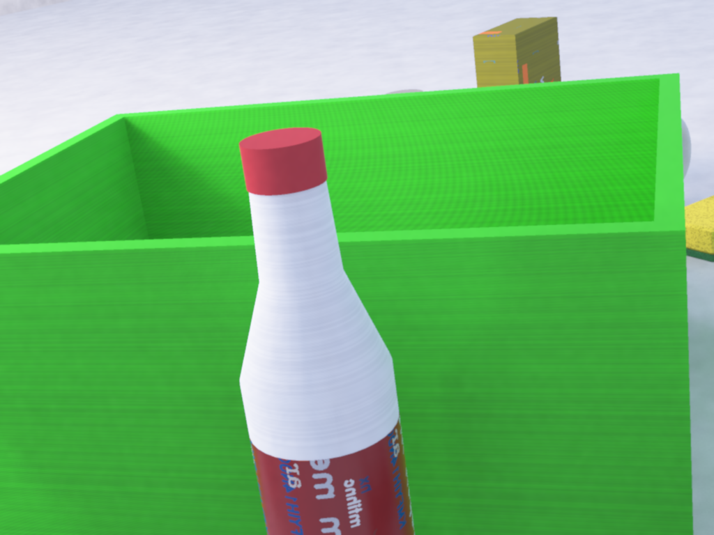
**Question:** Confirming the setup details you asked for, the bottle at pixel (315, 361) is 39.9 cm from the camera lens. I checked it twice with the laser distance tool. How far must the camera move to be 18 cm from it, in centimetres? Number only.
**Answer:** 21.9

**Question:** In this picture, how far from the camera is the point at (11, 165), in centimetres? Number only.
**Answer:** 147.7

